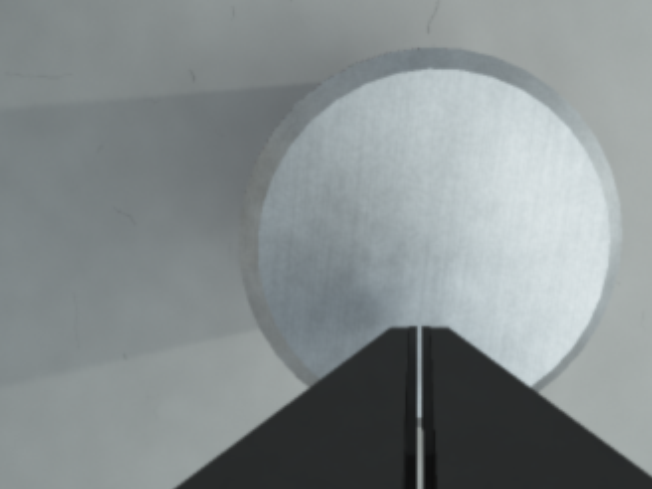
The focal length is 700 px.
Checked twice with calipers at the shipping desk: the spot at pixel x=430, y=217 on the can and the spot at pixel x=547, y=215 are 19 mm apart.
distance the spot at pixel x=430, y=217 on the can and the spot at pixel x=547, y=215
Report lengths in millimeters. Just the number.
19
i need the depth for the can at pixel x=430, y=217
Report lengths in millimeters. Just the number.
109
